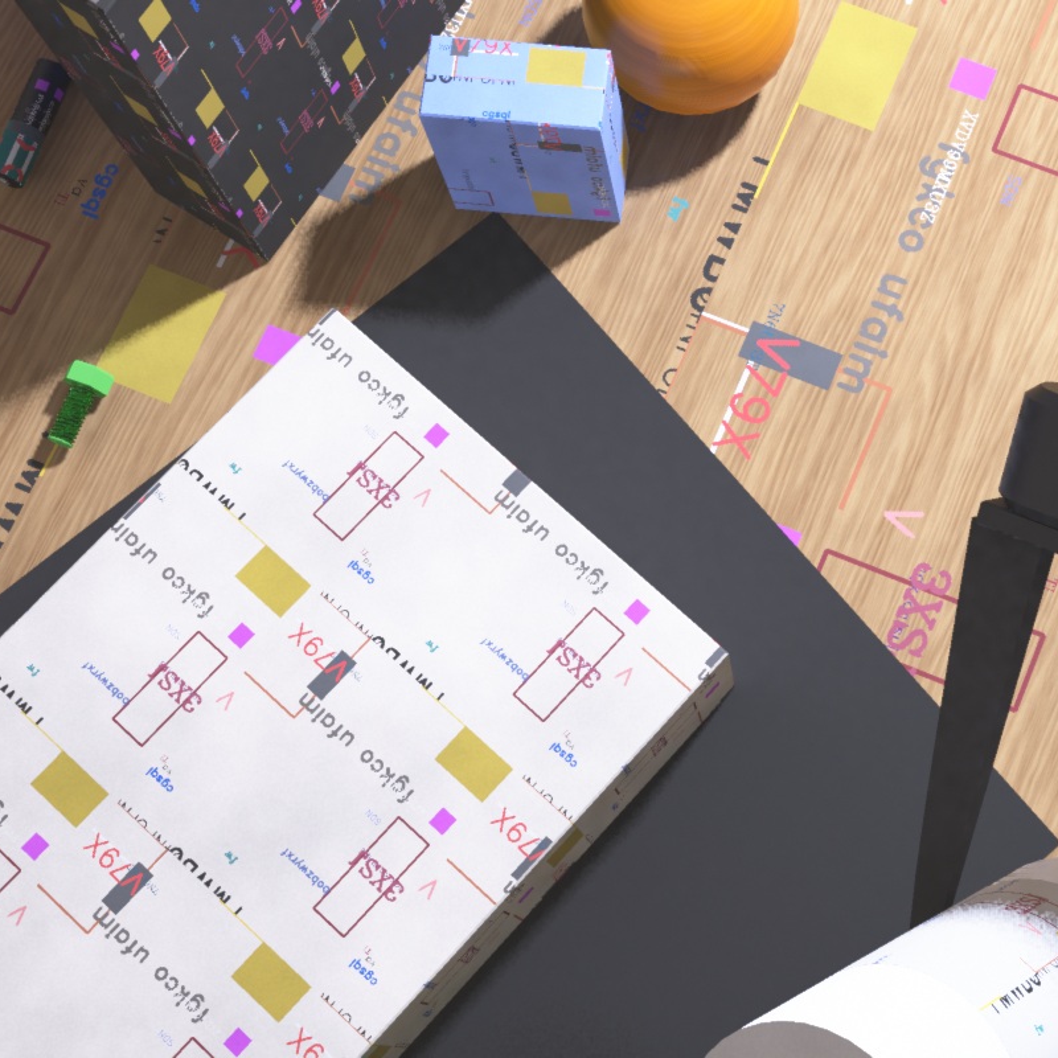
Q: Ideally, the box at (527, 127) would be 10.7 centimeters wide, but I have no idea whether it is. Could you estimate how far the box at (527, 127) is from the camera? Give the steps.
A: Physical span ≈ 7.8 cm
Opposite edges: (420, 120), (626, 137)
Span in pixels = √((626 - 420)² + (137 - 120)²) = 207 px
Focal length ≈ 2090 px
Depth = focal length × physical span / span in pixels = 2090 × 7.8 / 207 = 78.8 cm
